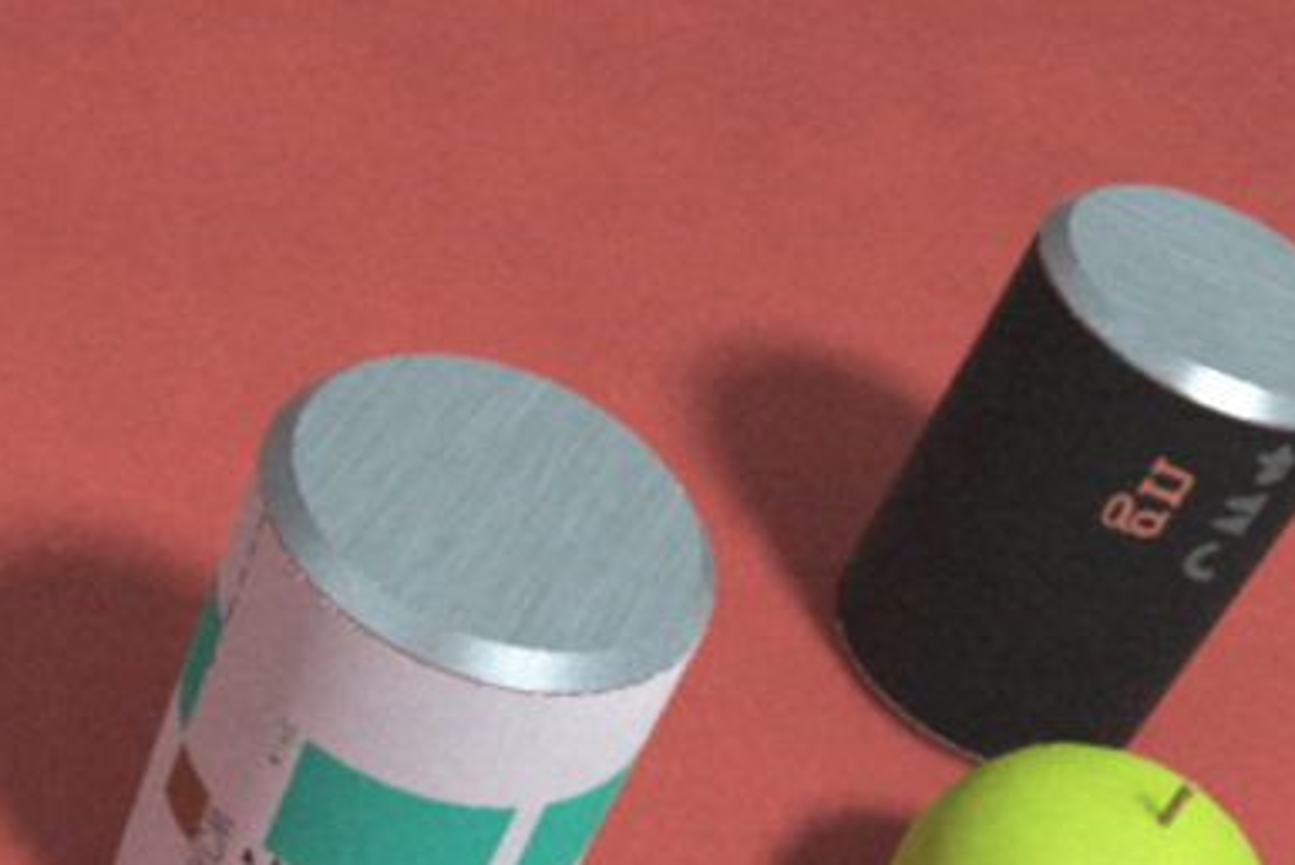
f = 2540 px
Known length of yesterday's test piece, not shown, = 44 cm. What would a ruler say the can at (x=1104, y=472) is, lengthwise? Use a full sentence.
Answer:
The longest visible dimension of the can at (x=1104, y=472) is 12.6 cm.
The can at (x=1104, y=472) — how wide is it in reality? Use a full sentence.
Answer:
The physical width of the can at (x=1104, y=472) comes out to 7.1 cm.
